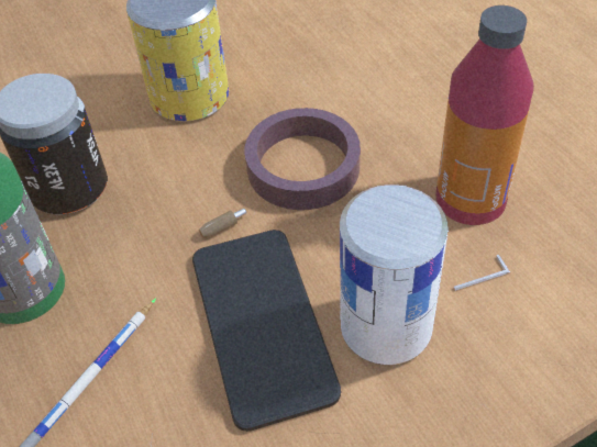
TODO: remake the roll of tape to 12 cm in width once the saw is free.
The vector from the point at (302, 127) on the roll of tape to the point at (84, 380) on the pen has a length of 28 cm.
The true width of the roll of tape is 9 cm.
